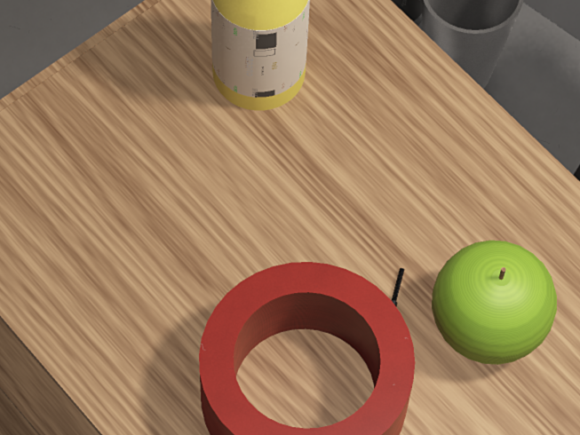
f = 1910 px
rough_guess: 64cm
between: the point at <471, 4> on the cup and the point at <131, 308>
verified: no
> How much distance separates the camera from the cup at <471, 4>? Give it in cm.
The distance between the lens and the cup at <471, 4> is 147.6 centimetres.
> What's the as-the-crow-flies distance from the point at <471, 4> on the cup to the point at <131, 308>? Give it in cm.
The distance from the point at <471, 4> on the cup to the point at <131, 308> is 52.7 centimetres.
